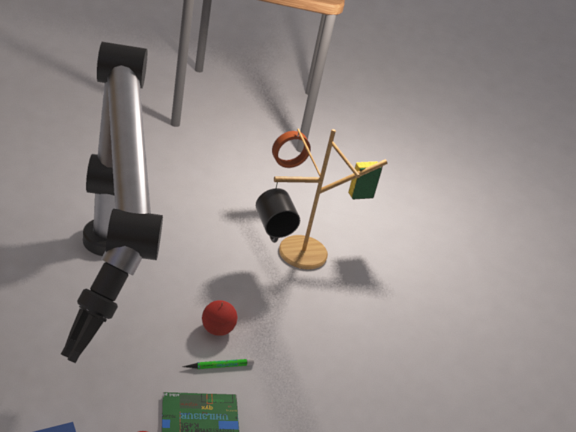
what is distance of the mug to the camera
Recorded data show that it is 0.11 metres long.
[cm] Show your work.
Real size ~ 11.0 cm (from the question)
Edges: (266, 191), (288, 235)
Apparent size = sqrt((288 - 266)**2 + (235 - 191)**2) = 49 px
Focal length ~ 770 px
Depth = focal length * real size / apparent size = 770 * 11.0 / 49 = 172.9 cm
